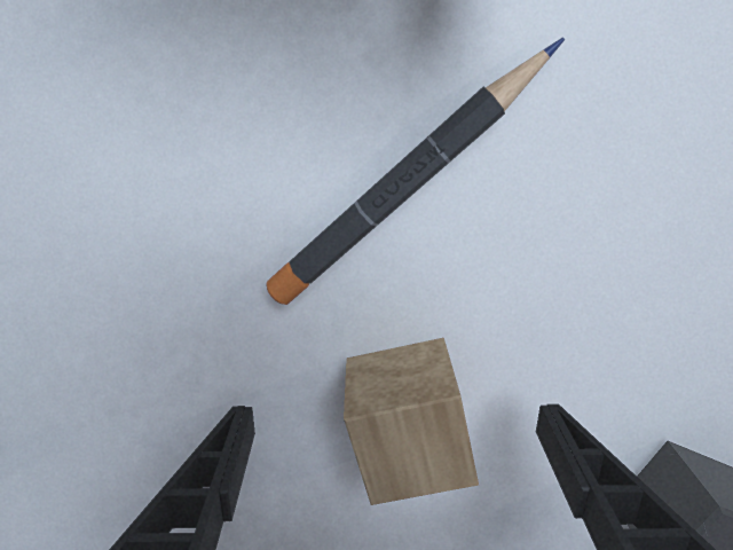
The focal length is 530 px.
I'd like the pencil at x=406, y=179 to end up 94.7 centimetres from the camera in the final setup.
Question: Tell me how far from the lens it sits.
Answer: Roughly 14 centimetres

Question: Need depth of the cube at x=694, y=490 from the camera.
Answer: Roughly 16.7 centimetres

